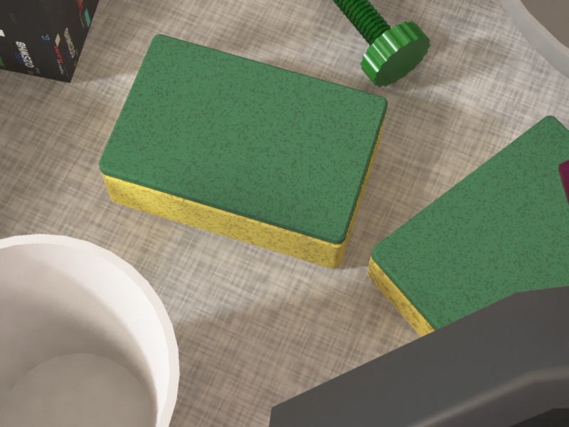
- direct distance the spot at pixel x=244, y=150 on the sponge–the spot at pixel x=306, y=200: 31 millimetres
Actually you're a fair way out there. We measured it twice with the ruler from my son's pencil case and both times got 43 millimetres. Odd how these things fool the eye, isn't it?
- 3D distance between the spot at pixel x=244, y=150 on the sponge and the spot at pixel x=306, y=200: 43 millimetres
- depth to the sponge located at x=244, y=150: 544 millimetres
